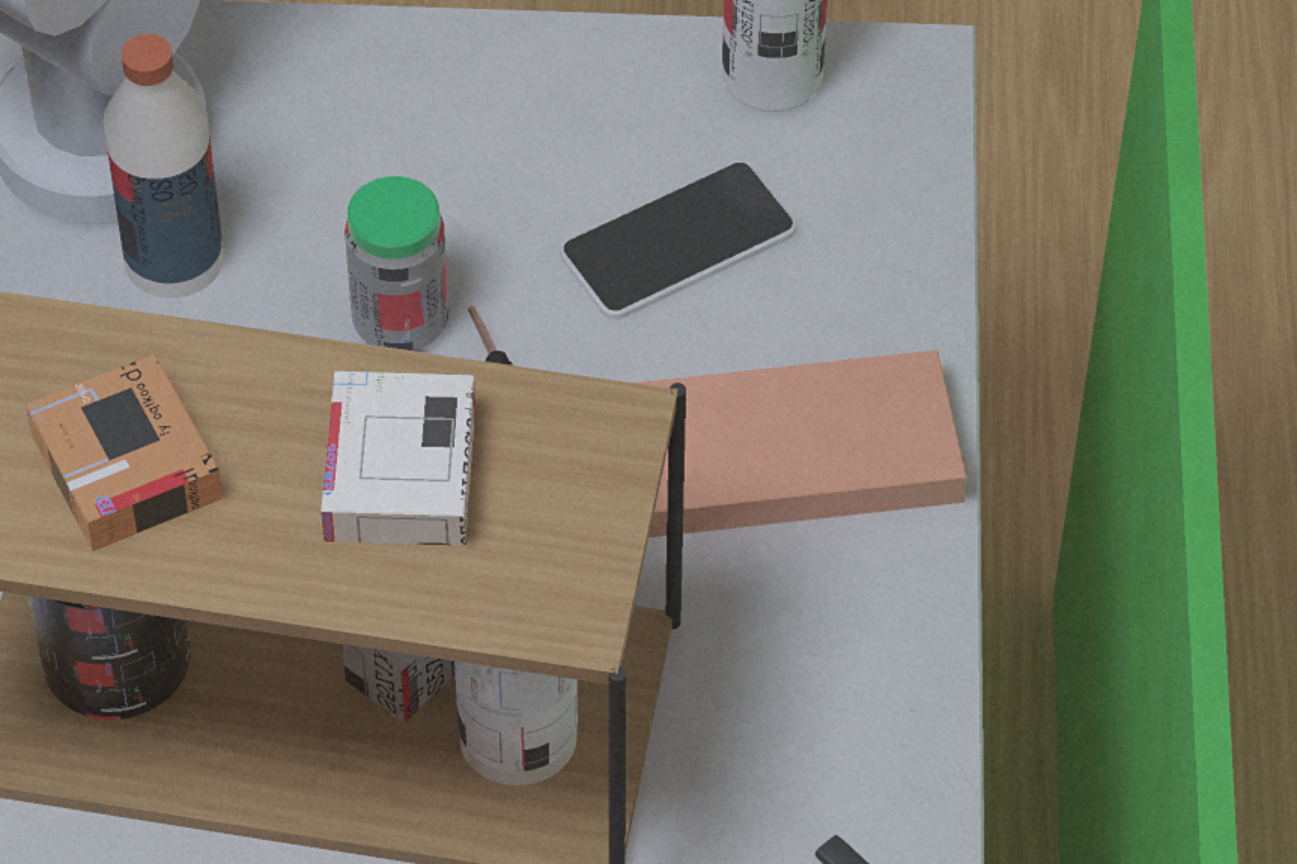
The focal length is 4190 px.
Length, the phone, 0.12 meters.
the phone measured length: 0.12 meters.
